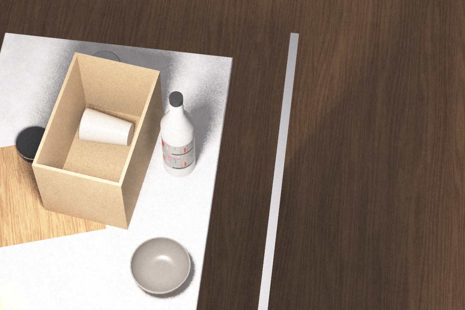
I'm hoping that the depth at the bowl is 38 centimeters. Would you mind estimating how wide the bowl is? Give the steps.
Distance ≈ 254.8 cm
Edges: (129, 265), (190, 265)
Apparent size = 190 − 129 = 61 px
Focal length ≈ 1140 px
Actual size = distance × apparent size ÷ focal length = 254.8 × 61 ÷ 1140 = 13.6 cm
